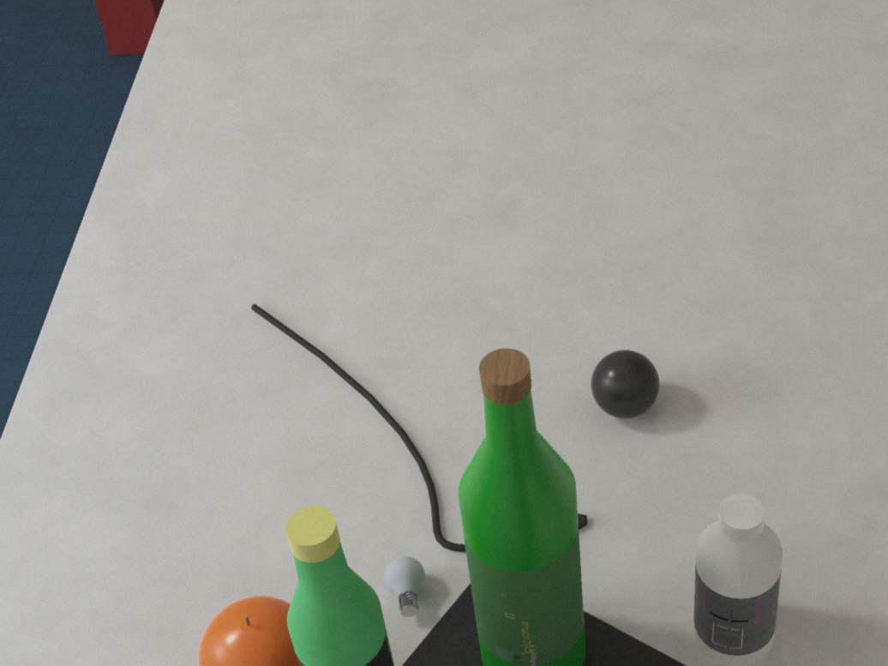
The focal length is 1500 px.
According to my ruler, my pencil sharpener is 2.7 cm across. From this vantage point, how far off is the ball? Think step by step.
True size ≈ 5.6 cm
Endpoints: (591, 384), (659, 384)
Apparent size = 659 - 591 = 68 px
Depth = focal length × true size / apparent size = 1500 × 5.6 / 68 = 123.5 cm
